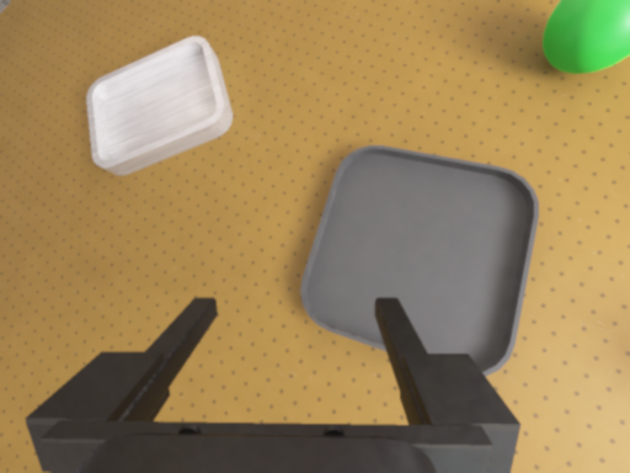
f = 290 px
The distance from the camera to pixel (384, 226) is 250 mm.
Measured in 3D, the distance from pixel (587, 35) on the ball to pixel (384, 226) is 197 mm.
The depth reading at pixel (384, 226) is 250 mm.
